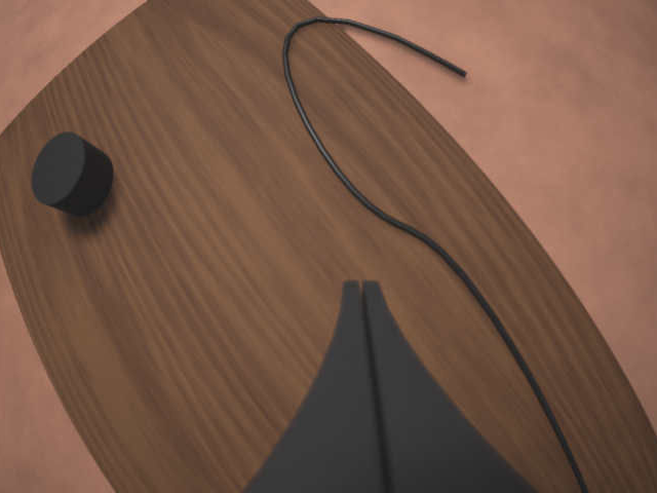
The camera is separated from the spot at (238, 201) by 7.6in.
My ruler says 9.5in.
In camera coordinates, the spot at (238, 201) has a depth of 9.5in.
